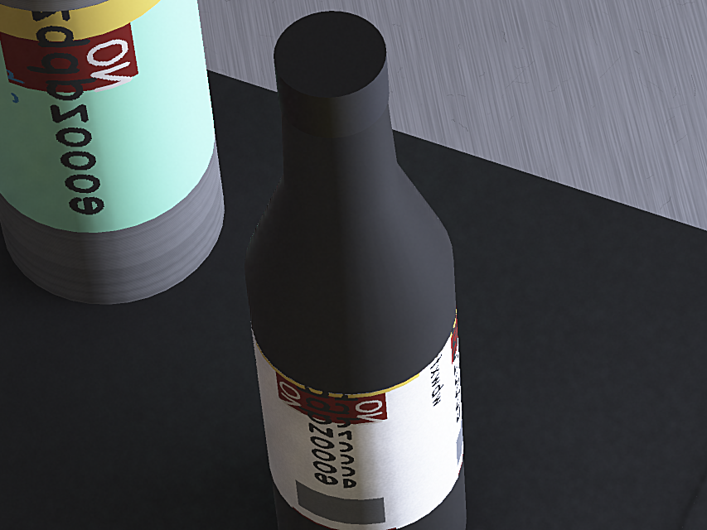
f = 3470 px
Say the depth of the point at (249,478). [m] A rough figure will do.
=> 1.12 m
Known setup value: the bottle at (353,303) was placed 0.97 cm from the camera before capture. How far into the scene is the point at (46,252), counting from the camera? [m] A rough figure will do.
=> 1.15 m
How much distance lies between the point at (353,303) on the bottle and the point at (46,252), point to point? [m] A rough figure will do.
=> 0.2 m
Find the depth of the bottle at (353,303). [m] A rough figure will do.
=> Roughly 0.97 m. The 0.97 cm figure must have the wrong number or unit.
